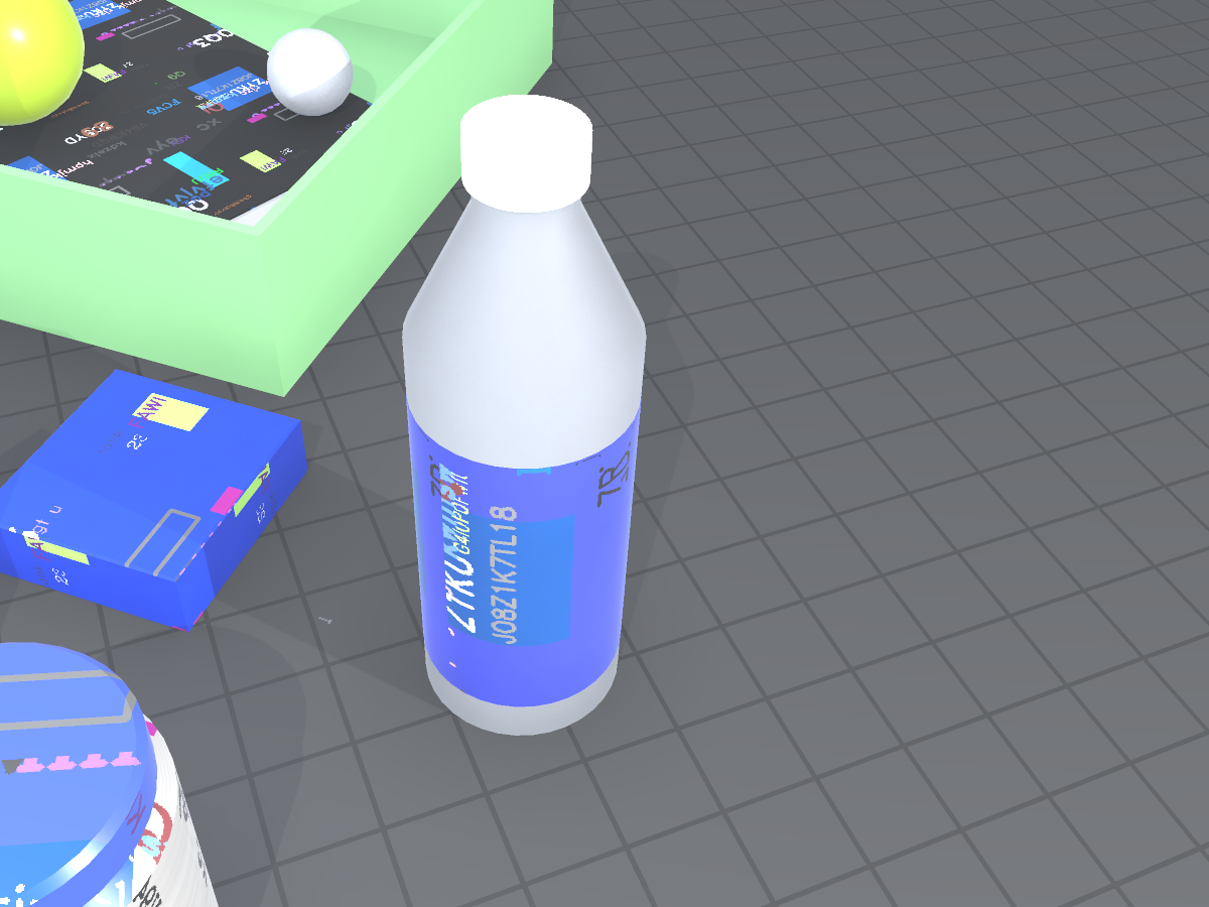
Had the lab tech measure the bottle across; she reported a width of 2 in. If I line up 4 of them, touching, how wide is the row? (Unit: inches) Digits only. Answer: 8
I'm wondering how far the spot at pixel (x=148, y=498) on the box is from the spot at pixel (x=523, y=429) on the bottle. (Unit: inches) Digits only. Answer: 6
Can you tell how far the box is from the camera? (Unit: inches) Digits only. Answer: 15
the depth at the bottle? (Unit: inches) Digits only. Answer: 11
